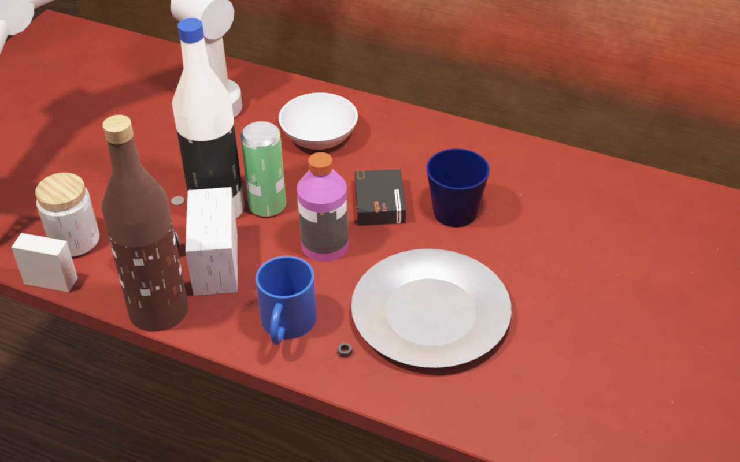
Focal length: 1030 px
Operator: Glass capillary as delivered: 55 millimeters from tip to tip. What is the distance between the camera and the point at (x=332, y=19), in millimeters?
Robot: approximately 1716 millimeters
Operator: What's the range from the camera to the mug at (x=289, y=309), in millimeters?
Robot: approximately 1252 millimeters
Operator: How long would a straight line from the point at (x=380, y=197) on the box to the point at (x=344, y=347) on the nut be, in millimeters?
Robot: approximately 257 millimeters
